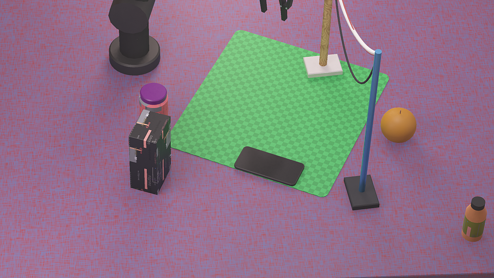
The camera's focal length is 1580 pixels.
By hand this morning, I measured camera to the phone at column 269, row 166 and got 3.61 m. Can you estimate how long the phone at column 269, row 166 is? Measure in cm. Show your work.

Depth ≈ 361.0 cm (as stated)
Opposite edges: (238, 156), (300, 175)
Apparent span = √((300 − 238)² + (175 − 156)²) = 65 px
Actual span = depth × apparent span / focal length = 361.0 × 65 / 1580 = 14.9 cm
